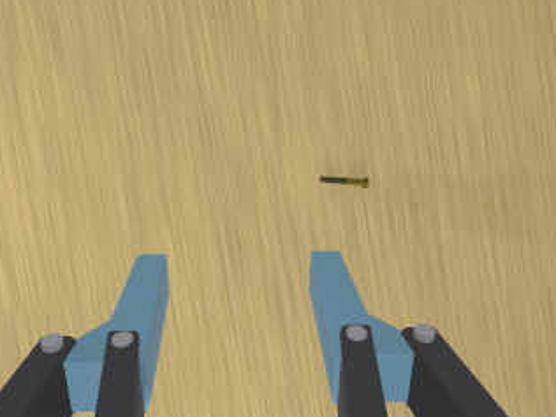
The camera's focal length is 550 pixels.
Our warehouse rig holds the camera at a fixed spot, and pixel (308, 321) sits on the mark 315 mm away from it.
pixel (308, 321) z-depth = 315 mm.
